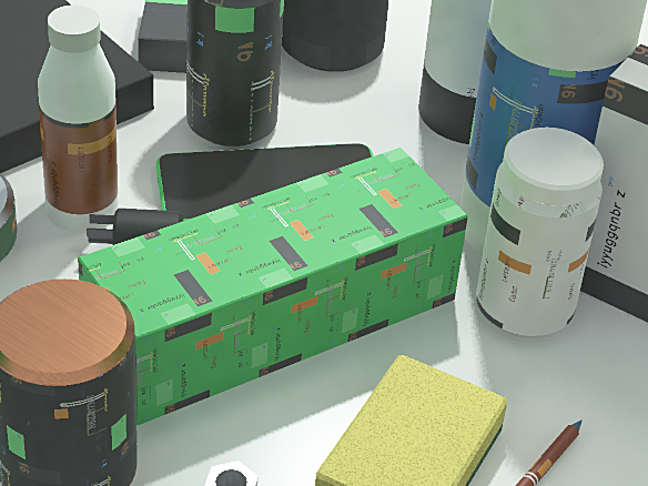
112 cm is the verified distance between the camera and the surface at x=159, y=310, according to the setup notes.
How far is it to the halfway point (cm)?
56 cm

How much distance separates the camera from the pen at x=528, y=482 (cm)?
113 cm

